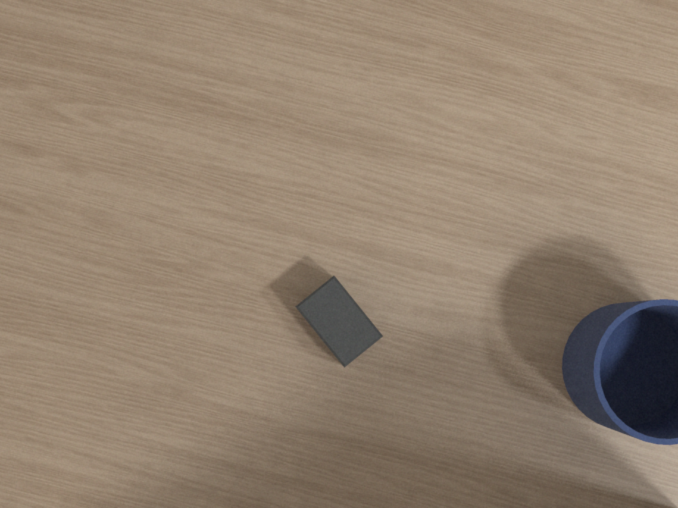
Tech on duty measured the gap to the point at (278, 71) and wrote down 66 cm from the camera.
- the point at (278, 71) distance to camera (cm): 66
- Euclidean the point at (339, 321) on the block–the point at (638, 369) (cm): 15.7
